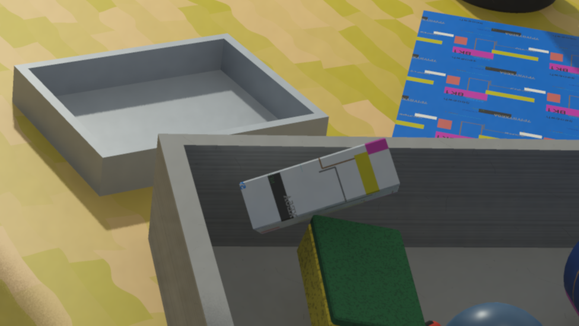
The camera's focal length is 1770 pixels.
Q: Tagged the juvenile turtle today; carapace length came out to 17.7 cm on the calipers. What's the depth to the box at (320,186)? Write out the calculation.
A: Actual size ≈ 8.5 cm
Edges: (247, 209), (393, 163)
Size in pixels = √((393 - 247)² + (209 - 163)²) = 153 px
Distance from the camera = focal length × actual size / size in pixels = 1770 × 8.5 / 153 = 98.3 cm
